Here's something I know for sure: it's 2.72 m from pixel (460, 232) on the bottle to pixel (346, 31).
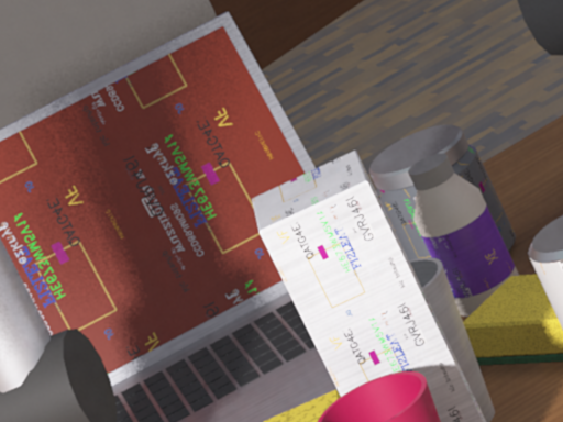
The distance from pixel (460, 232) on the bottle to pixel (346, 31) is 2.72 m.
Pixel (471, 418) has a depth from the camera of 1.4 m.
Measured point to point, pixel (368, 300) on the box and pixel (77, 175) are 0.45 m apart.
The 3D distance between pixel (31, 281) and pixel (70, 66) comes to 1.14 m.
